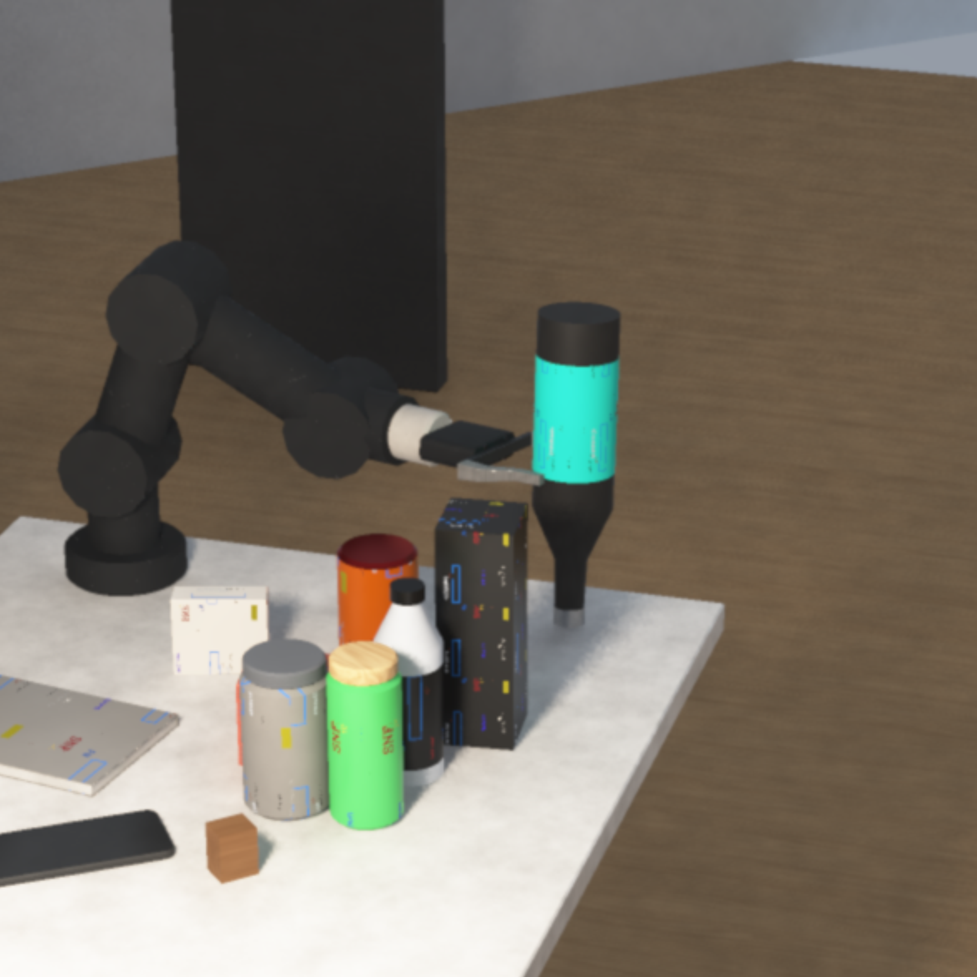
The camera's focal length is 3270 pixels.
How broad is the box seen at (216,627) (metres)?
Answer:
0.09 m
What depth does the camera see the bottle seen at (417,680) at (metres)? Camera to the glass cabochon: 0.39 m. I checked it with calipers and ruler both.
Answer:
2.76 m
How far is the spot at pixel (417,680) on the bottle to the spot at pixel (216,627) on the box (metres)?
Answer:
0.29 m
